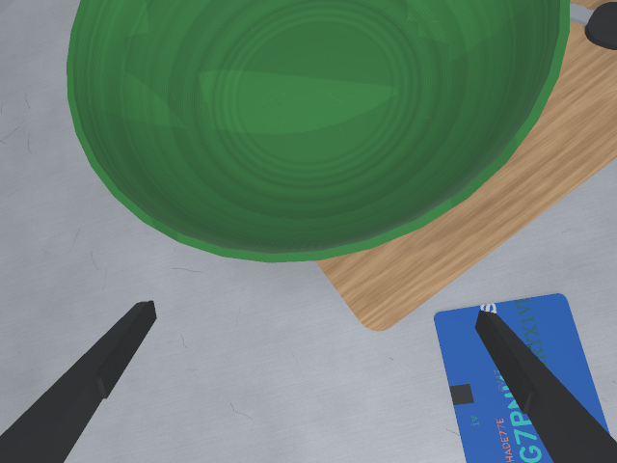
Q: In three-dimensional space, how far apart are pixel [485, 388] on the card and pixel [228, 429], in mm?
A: Around 112 mm
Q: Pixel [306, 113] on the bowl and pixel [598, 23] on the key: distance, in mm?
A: Around 142 mm
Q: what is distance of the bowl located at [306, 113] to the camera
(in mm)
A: Around 192 mm
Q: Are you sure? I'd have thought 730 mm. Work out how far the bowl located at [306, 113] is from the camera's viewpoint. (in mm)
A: Around 192 mm
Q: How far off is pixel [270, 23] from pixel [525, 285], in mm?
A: Around 182 mm
